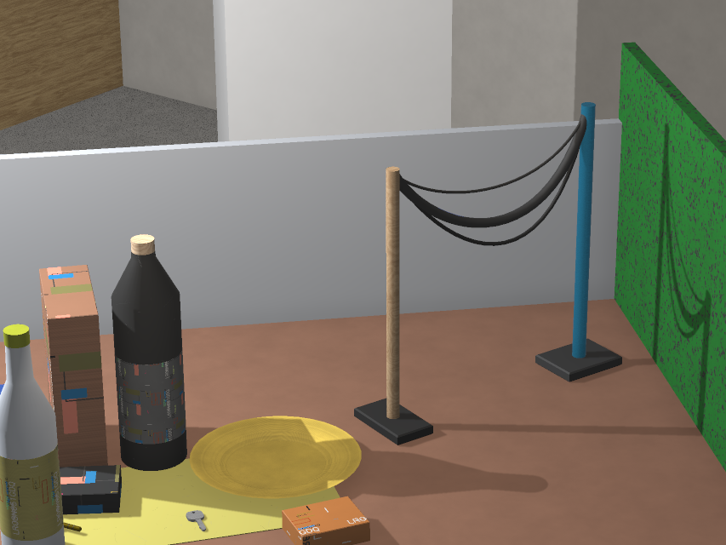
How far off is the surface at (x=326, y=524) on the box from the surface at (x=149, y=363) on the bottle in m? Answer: 0.32 meters.
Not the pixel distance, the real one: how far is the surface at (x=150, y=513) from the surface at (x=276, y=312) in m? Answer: 0.59 meters.
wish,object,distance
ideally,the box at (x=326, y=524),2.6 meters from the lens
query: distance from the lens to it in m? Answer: 2.54 meters.
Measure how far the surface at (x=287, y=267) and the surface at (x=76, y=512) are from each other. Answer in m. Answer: 0.63 meters.
